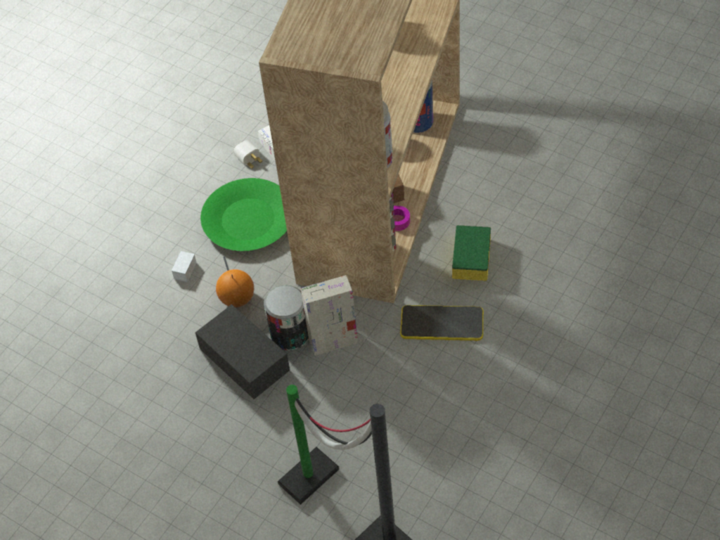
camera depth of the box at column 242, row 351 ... 2.3 m
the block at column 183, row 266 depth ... 2.5 m
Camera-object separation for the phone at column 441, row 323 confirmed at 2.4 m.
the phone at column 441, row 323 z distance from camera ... 2.4 m
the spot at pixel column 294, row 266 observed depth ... 2.4 m
